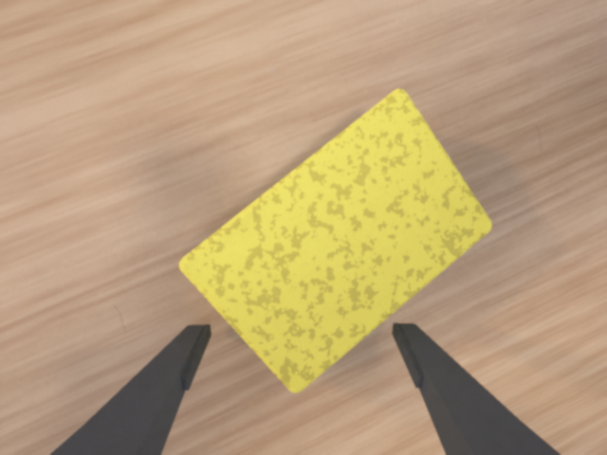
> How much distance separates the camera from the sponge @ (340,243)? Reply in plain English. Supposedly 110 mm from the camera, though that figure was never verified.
I'd estimate 99 mm.
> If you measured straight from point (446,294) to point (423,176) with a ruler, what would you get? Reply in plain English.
Approximately 71 mm.
